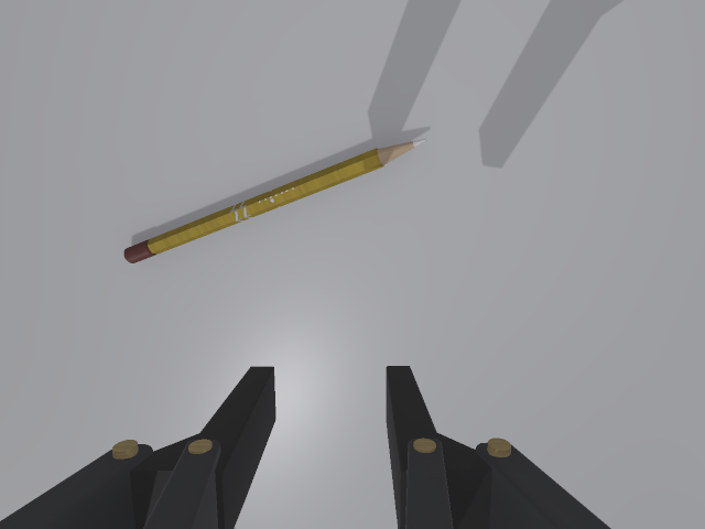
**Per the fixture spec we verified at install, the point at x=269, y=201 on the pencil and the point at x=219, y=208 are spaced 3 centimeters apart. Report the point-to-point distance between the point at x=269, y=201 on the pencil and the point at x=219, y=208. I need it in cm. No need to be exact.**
It comes to 3 centimeters.

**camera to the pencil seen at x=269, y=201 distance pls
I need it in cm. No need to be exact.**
20 centimeters.

